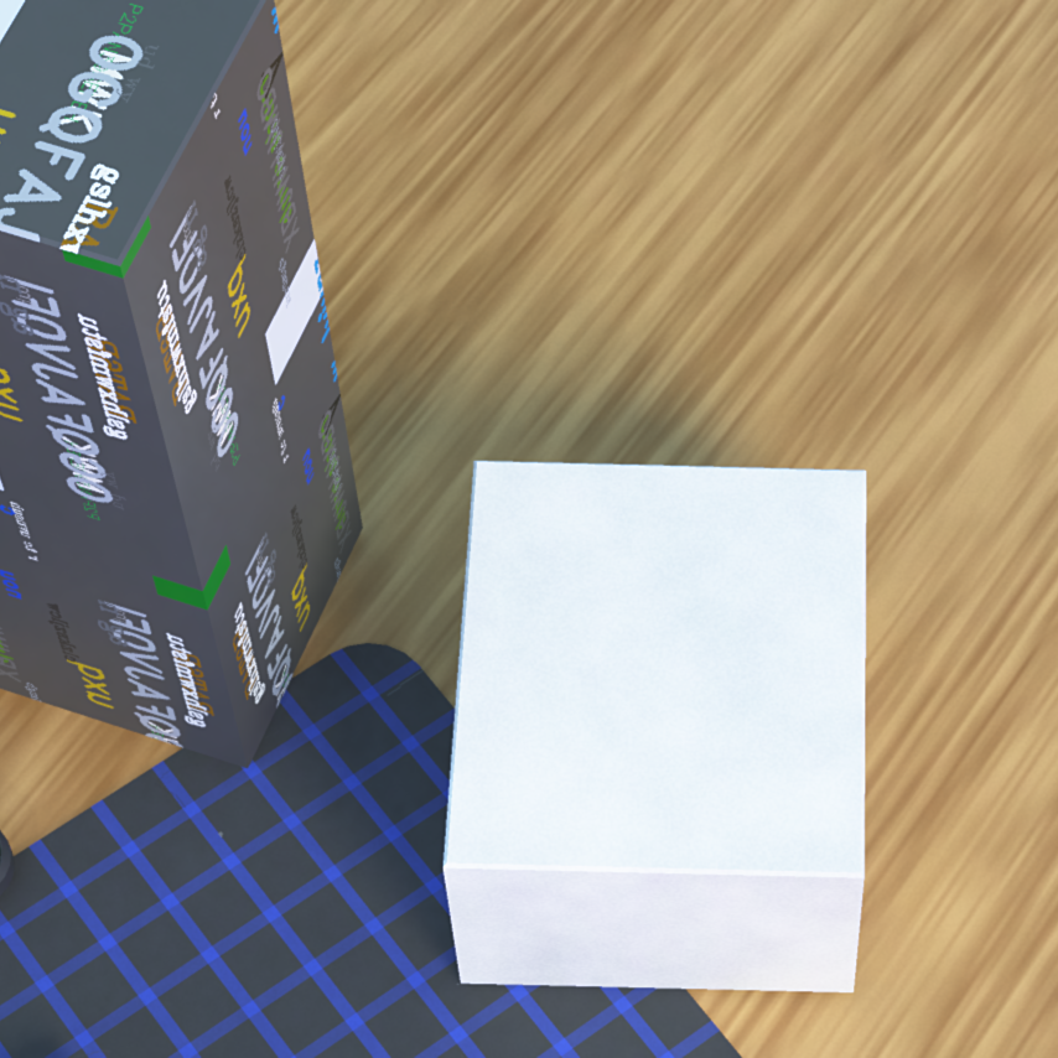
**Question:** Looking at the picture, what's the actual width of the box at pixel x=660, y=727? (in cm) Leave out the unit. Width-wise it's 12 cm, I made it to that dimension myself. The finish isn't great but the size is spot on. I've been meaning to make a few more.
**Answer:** 12

